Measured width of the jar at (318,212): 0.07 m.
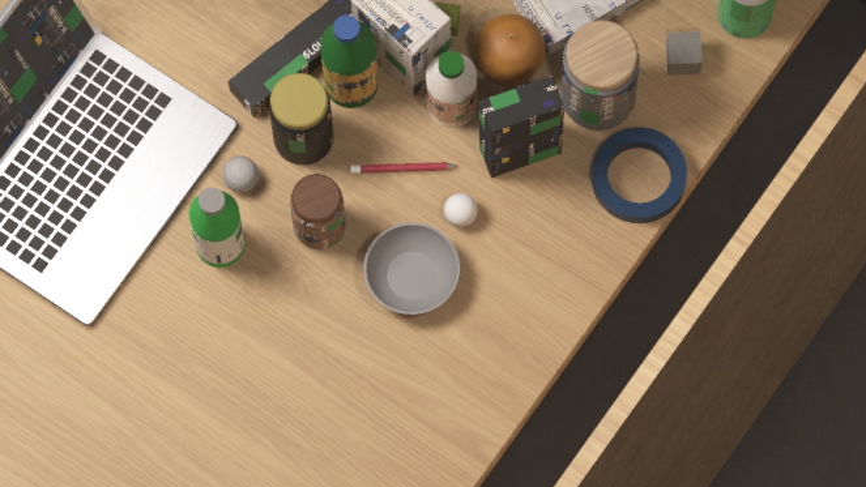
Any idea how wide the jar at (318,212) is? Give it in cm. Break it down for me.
Real size: about 7.0 cm (your figure)
There's nothing to calculate: the width is 7.0 cm.
